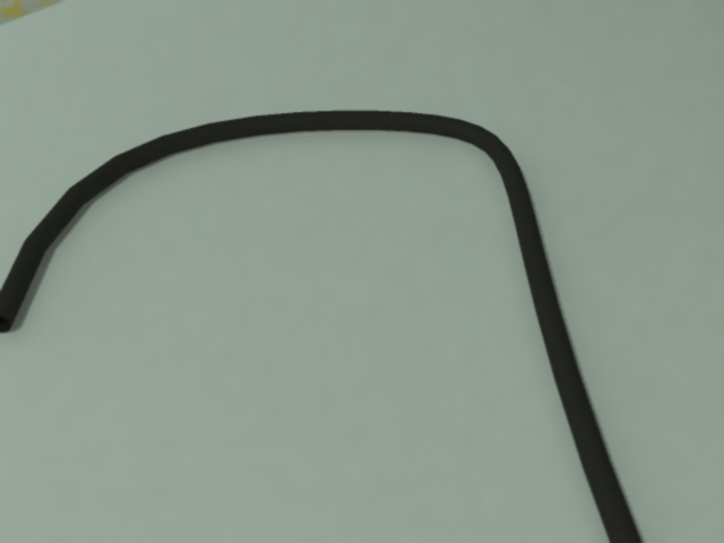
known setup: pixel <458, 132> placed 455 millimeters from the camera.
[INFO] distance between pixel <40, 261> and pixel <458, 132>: 186 millimeters
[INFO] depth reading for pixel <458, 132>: 455 millimeters
